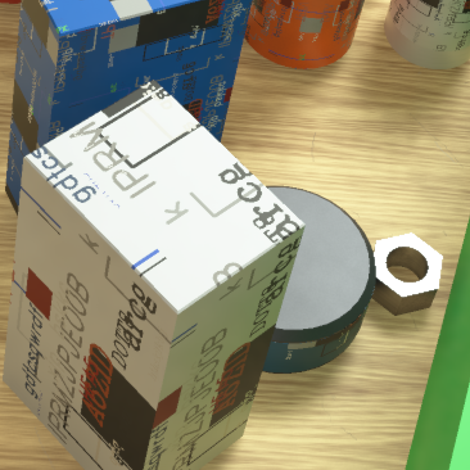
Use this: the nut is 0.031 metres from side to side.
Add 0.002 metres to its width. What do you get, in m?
0.033
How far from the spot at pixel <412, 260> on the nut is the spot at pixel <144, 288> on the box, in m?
0.244
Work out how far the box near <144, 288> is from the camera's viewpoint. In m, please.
0.687
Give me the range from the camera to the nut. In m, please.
0.908
